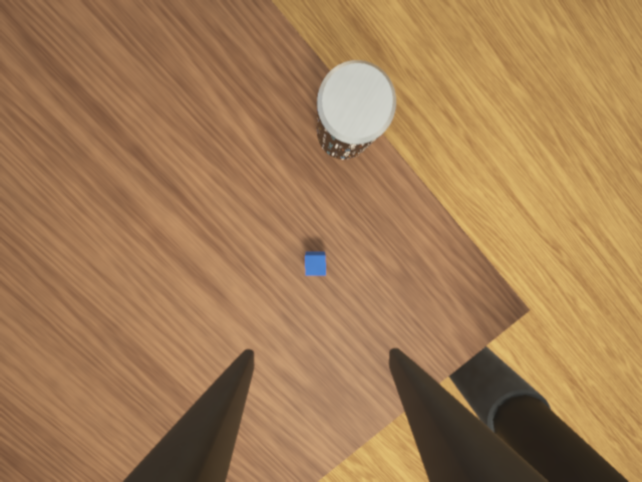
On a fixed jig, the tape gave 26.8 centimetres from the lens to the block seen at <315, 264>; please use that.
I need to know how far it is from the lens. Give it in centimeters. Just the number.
26.8
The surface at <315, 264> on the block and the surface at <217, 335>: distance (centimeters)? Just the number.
12.7
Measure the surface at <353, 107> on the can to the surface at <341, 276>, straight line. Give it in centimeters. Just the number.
15.9
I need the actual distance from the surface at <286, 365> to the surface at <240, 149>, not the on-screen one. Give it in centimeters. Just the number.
21.6
